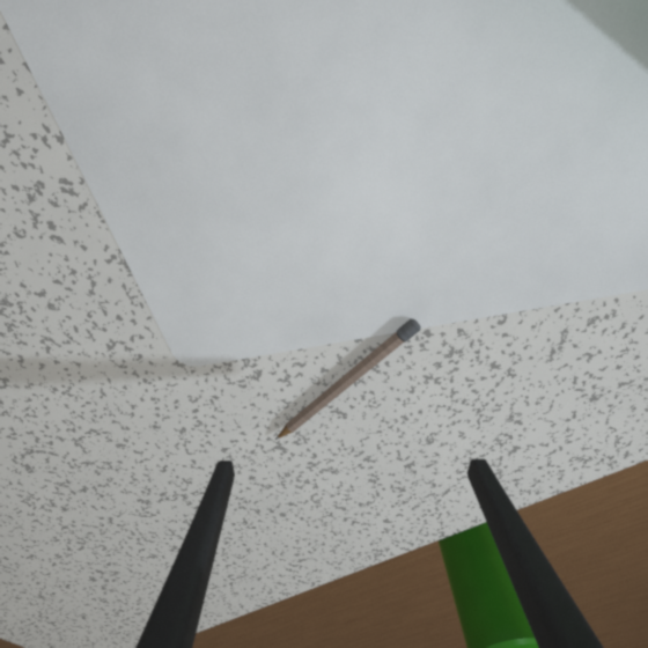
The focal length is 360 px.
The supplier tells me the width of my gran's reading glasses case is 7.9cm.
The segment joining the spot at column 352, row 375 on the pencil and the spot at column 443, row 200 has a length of 9.1cm.
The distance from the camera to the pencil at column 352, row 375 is 18.1cm.
